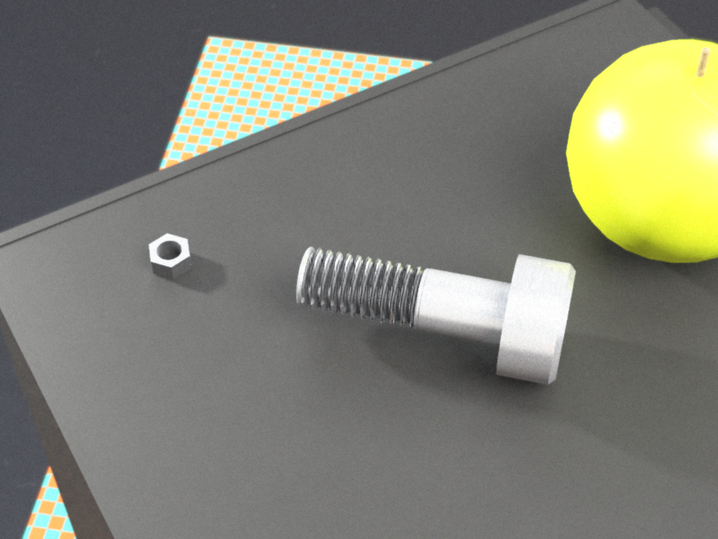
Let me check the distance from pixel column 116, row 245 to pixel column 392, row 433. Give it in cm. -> 12
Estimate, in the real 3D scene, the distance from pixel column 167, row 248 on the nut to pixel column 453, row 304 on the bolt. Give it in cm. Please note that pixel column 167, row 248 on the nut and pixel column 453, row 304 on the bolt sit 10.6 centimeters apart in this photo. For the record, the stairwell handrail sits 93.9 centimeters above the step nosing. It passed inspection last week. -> 10.6
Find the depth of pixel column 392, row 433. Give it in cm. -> 41.3
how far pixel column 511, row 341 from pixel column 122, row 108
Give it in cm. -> 150.8
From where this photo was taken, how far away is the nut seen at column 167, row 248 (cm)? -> 45.7
